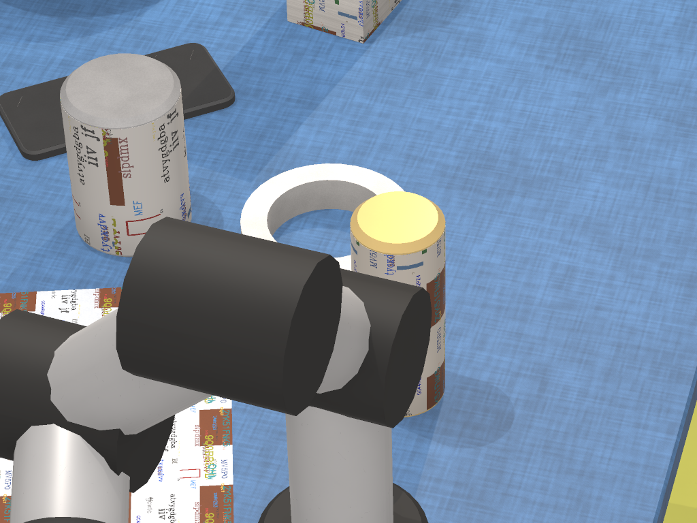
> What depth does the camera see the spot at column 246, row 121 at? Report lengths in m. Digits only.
1.68
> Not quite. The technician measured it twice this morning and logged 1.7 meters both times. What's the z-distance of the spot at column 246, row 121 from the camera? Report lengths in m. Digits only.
1.7
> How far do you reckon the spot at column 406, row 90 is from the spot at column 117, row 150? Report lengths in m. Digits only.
0.27
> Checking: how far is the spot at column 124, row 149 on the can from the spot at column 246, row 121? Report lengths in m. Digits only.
0.18
